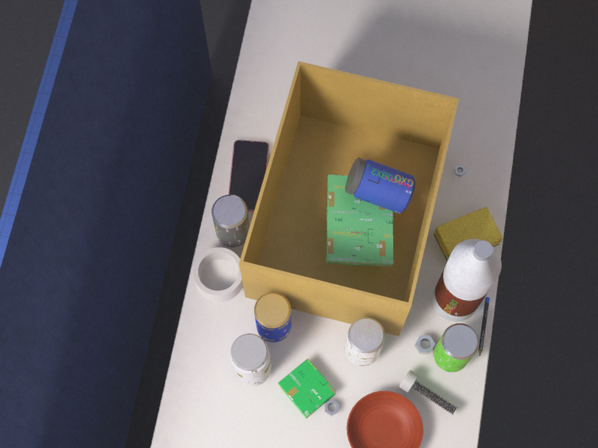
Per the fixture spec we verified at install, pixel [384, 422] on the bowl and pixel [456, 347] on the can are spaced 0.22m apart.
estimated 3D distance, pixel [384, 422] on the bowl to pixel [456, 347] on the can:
0.22m
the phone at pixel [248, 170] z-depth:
2.21m
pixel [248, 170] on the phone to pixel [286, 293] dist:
0.33m
